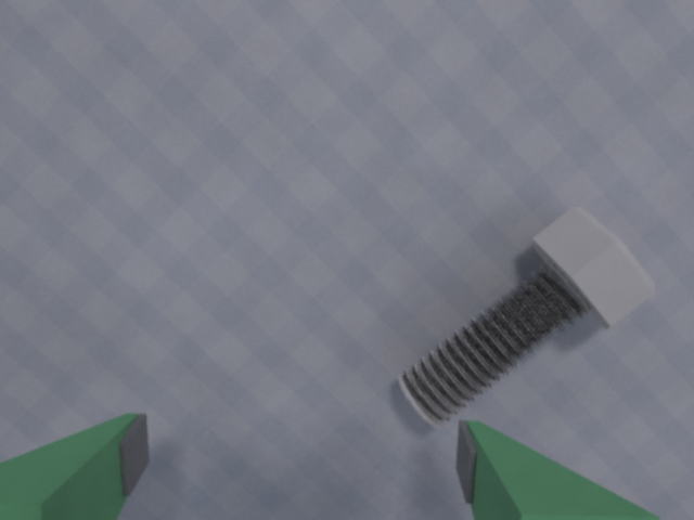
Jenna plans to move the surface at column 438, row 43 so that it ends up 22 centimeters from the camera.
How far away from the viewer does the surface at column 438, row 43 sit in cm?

17.5

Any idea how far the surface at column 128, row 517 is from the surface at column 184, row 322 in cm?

7.5

